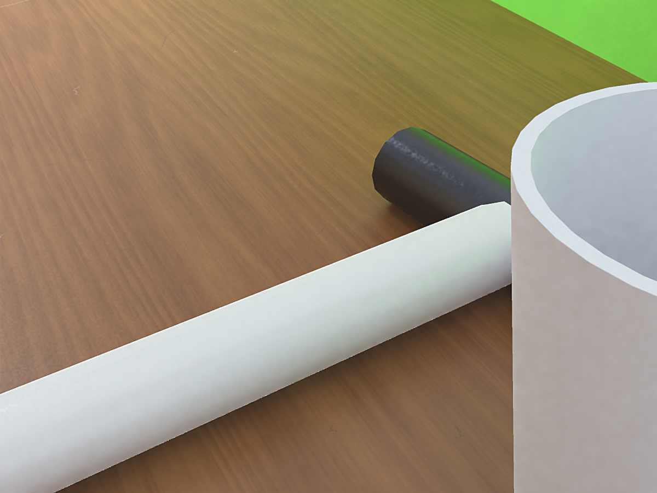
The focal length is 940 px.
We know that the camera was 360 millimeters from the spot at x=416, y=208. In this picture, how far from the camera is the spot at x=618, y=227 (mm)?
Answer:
218
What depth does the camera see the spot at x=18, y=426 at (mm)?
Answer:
239
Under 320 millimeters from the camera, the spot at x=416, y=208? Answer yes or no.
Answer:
No.
